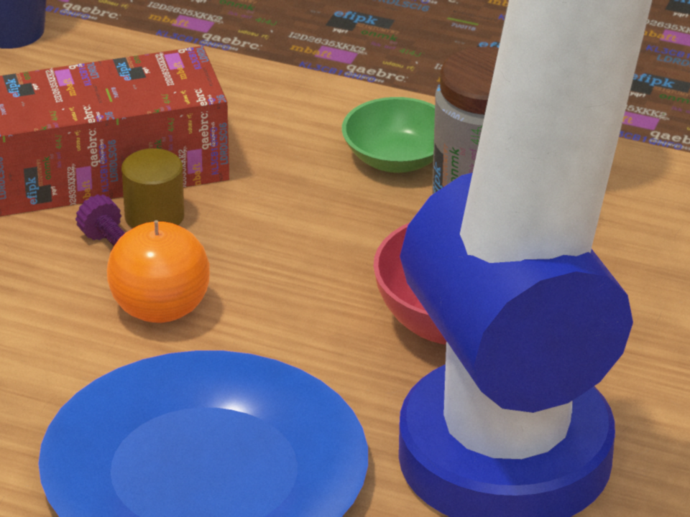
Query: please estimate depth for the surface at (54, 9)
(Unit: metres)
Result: Maybe 3.78 m.
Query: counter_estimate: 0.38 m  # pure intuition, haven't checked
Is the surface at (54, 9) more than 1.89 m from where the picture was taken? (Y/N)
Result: Y
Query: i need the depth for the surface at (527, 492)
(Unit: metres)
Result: 1.56 m, roughly.
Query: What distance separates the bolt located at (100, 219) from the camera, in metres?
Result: Roughly 1.79 m.
